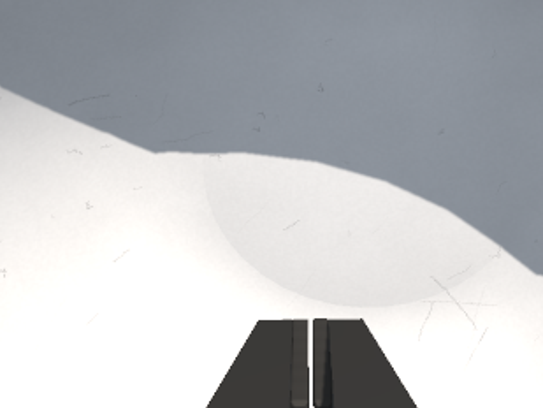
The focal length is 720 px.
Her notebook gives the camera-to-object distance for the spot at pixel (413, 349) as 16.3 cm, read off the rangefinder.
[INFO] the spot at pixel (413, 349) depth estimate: 16.3 cm
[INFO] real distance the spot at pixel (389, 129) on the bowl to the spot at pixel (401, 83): 1 cm
